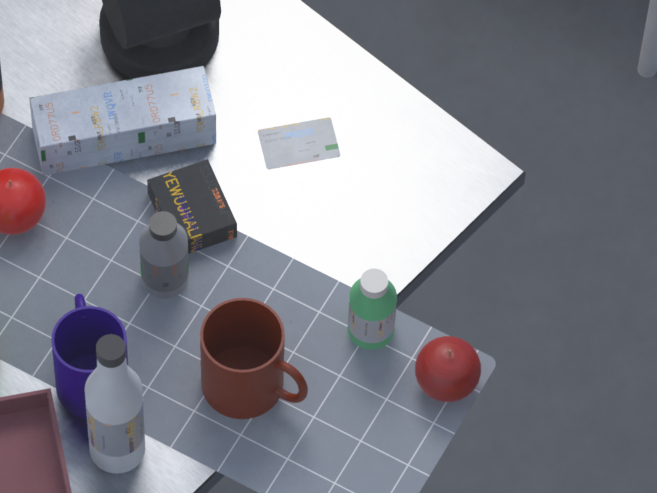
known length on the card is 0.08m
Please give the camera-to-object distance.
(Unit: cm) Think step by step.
Physical size = 8.0 cm, as given
Endpoints: (261, 149), (335, 136)
Size in the image = √((335 − 261)² + (149 − 136)²) = 75 px
Focal length ≈ 3510 px
Depth = focal length × physical size ÷ size in the image = 3510 × 8.0 ÷ 75 = 374.4 cm
